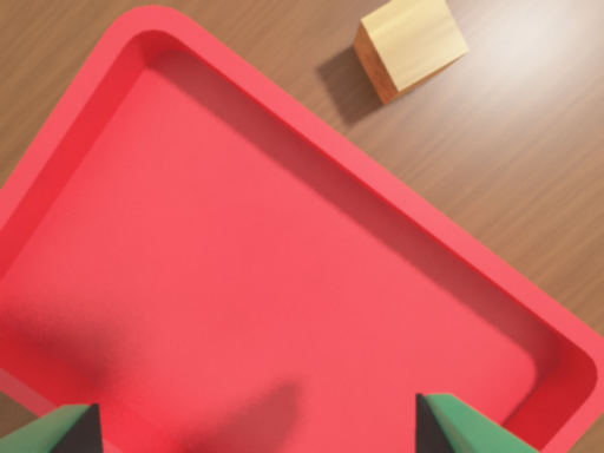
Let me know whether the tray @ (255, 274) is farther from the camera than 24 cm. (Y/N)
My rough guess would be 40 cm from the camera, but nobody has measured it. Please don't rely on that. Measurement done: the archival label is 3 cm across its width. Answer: N
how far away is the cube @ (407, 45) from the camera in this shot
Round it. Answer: roughly 11 cm
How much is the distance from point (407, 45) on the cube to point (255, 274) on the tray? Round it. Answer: roughly 8 cm
